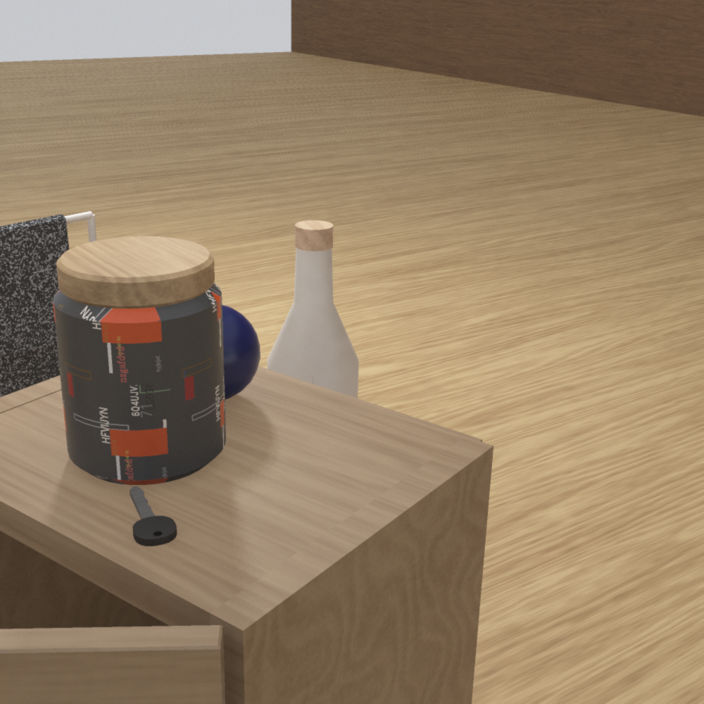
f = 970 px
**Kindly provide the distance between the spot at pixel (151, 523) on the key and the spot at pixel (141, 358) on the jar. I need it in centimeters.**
Roughly 7.5cm in a straight line.

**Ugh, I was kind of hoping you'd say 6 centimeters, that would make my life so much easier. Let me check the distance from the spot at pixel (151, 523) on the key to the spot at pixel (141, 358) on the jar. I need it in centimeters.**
Around 7.5cm.

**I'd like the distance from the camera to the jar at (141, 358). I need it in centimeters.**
Looks like 44.3cm.

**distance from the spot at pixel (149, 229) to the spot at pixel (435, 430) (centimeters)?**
Roughly 145.5cm in a straight line.

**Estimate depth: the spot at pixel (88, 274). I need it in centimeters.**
Approximately 43.6cm.

